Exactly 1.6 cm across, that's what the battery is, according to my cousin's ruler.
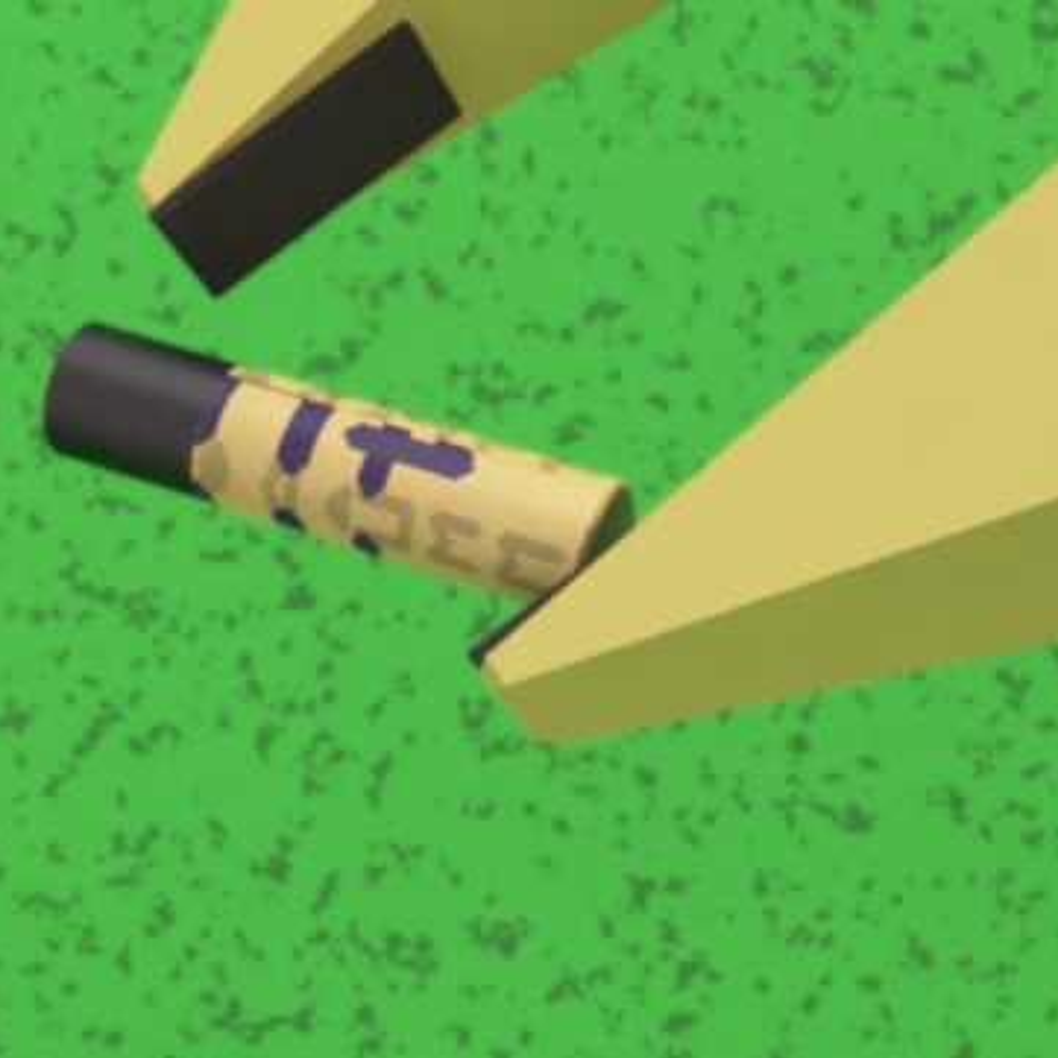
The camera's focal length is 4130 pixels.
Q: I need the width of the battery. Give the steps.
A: Physical span: about 1.6 cm (given)
So the width is 1.6 cm.
